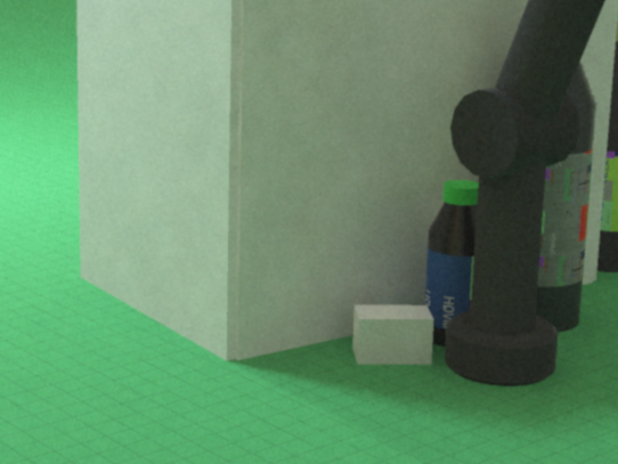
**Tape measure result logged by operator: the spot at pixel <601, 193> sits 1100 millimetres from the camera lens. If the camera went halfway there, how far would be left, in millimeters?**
550 millimetres

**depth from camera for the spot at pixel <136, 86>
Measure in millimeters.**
981 millimetres

